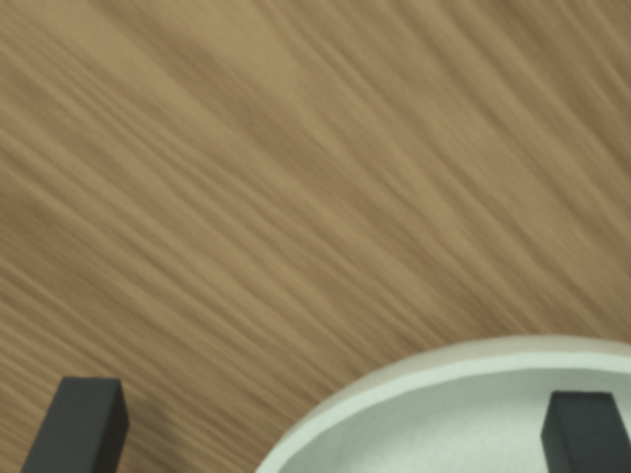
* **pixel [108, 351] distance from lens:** 144 millimeters.
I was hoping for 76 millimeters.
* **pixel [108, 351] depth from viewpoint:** 144 millimeters.
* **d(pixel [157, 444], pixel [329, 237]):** 61 millimeters.
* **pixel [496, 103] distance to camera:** 113 millimeters.
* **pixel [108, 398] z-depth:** 131 millimeters.
